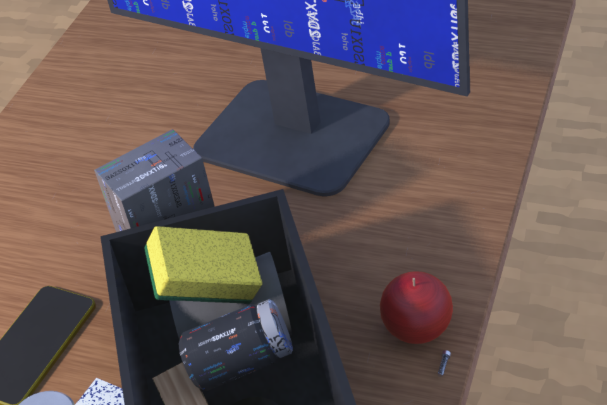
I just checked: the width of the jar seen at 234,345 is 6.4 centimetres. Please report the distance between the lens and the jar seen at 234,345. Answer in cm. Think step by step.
Real size = 6.4 cm, as given
Opposite edges: (222, 315), (246, 374)
Size in pixels = √((246 - 222)² + (374 - 315)²) = 64 px
Focal length ≈ 1080 px
Distance = focal length × real size / size in pixels = 1080 × 6.4 / 64 = 108.0 cm
